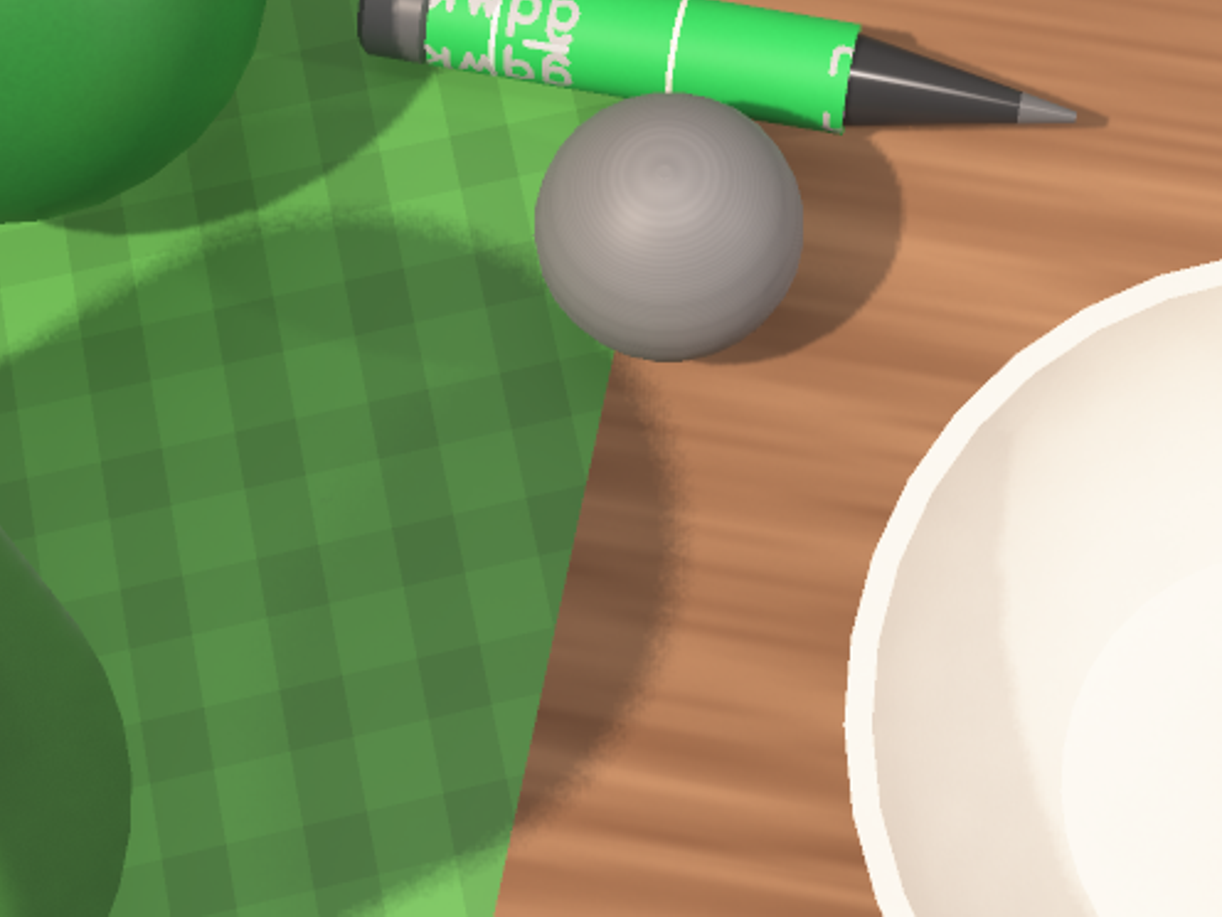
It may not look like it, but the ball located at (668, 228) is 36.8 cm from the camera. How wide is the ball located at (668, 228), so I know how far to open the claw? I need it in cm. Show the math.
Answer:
Distance from the camera = 36.8 cm (from the question)
Edges: (535, 226), (801, 226)
Size in pixels = 801 - 535 = 266 px
Focal length ~ 3040 px
Actual size = distance from the camera * size in pixels / focal length = 36.8 * 266 / 3040 = 3.2 cm
